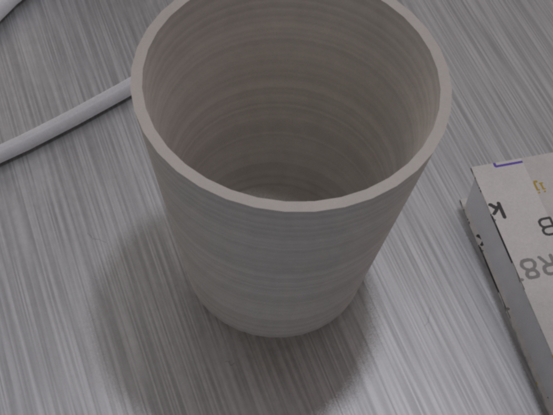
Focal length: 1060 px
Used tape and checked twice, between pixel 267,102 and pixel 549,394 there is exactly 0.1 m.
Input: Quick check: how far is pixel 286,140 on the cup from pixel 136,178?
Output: Straight line: 0.045 m.
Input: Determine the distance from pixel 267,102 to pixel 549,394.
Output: I get 0.1 m.
